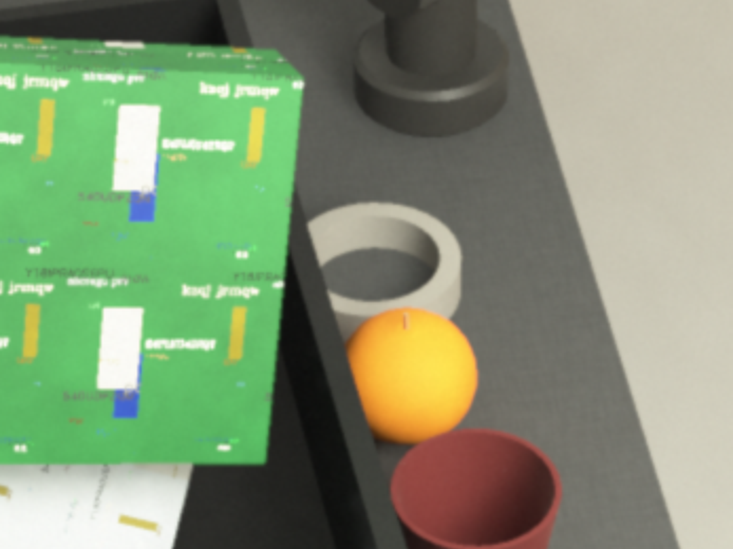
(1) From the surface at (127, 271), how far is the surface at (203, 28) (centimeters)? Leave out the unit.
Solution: 35
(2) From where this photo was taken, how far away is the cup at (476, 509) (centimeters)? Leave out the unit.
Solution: 123.2
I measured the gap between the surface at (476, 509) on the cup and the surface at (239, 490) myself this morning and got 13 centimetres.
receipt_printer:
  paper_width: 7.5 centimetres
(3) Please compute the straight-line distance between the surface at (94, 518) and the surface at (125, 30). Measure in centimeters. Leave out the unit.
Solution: 33.4
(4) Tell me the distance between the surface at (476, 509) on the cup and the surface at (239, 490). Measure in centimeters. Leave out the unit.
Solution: 13
